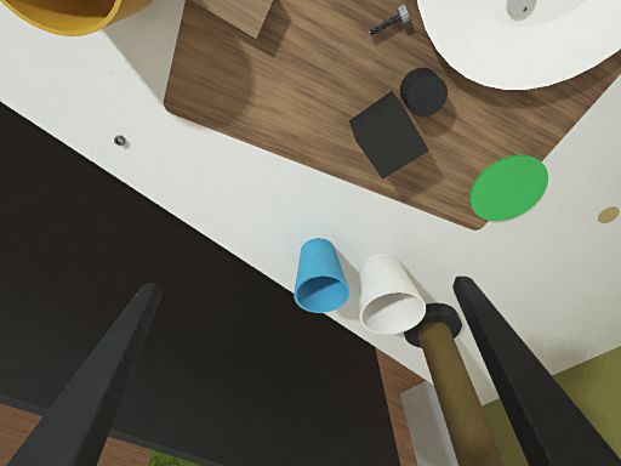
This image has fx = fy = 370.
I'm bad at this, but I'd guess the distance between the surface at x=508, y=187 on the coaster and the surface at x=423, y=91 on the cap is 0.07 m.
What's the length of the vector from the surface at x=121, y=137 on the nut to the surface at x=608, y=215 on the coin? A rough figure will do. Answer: 0.59 m
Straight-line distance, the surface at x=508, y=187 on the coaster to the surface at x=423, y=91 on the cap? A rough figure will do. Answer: 0.18 m
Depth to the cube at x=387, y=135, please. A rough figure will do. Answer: 0.35 m
